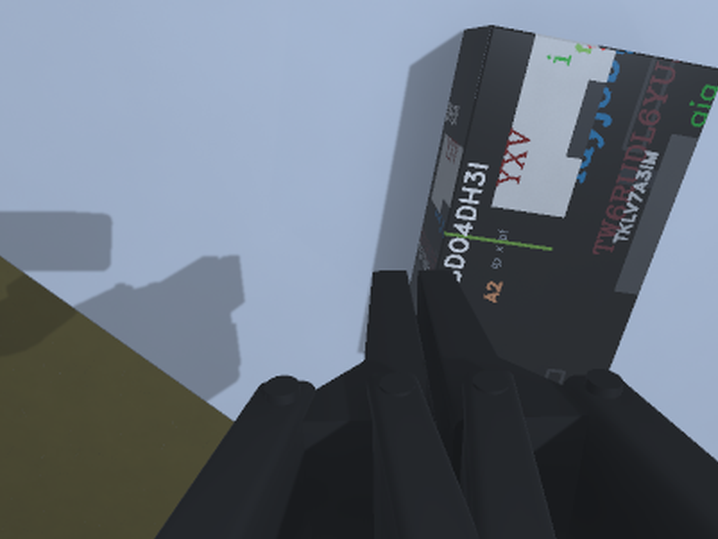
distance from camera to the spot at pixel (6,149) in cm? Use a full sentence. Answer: The depth at the spot at pixel (6,149) is 23.5 cm.
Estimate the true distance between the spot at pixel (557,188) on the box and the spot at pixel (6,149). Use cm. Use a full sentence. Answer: As the crow flies, the spot at pixel (557,188) on the box to the spot at pixel (6,149) is 23.6 cm.
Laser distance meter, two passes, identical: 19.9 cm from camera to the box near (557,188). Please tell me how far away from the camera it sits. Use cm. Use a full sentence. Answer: The z-distance from the camera to the box near (557,188) is 19.9 cm.
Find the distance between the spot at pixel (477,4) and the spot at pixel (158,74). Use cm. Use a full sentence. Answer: The spot at pixel (477,4) and the spot at pixel (158,74) are 13.7 cm apart.
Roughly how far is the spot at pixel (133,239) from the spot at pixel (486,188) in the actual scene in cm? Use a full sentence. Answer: The distance from the spot at pixel (133,239) to the spot at pixel (486,188) is 16.4 cm.
